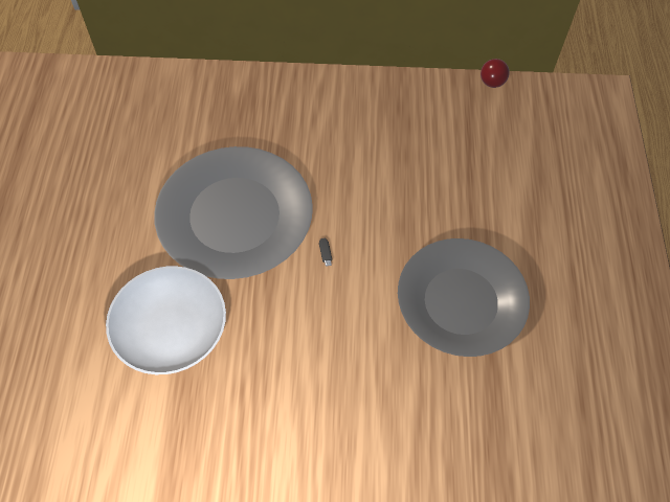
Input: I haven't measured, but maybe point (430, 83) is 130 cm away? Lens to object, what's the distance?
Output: 113.4 cm
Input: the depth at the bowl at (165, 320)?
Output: 92.7 cm
